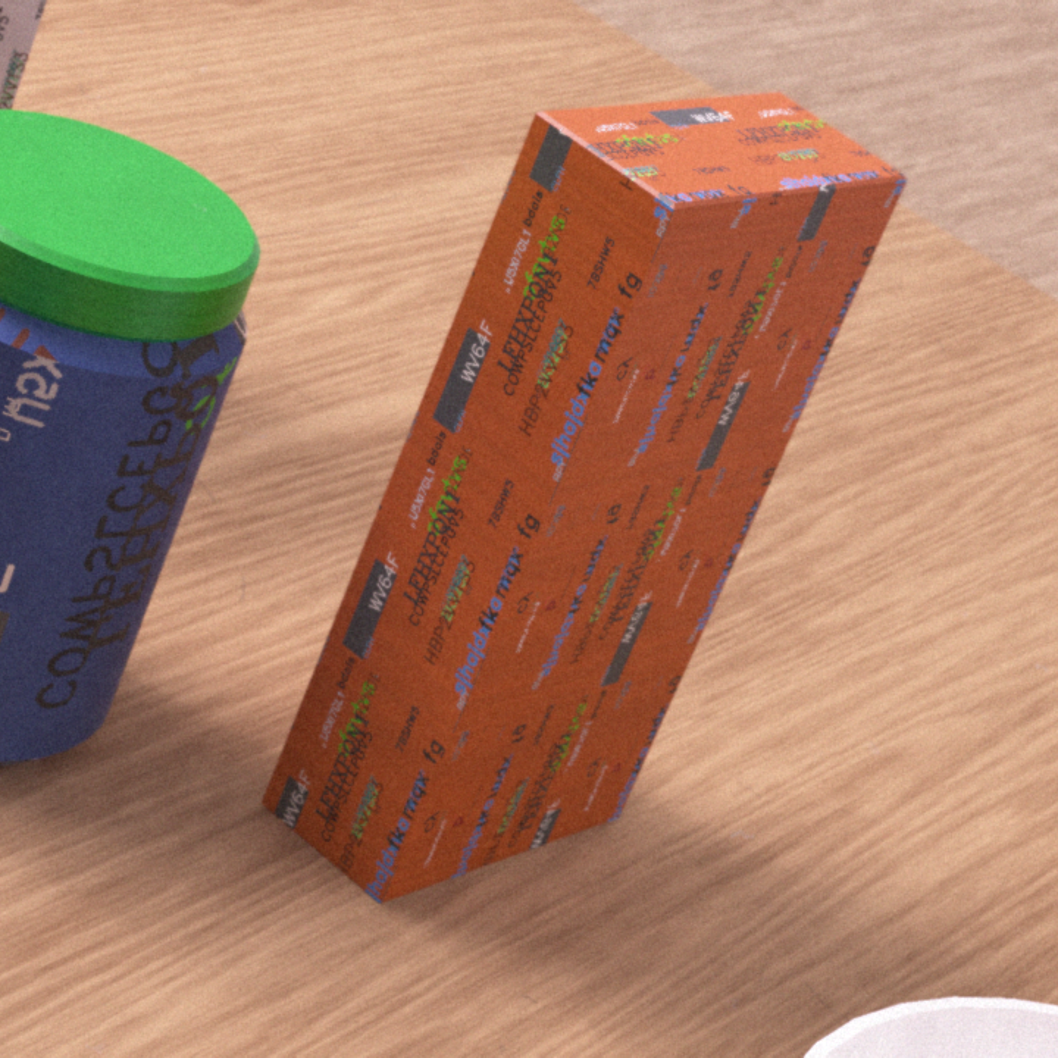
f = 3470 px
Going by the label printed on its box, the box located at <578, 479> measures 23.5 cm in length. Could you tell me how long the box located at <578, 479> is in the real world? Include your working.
Actual size ≈ 23.5 cm, as given
So the length is 23.5 cm.
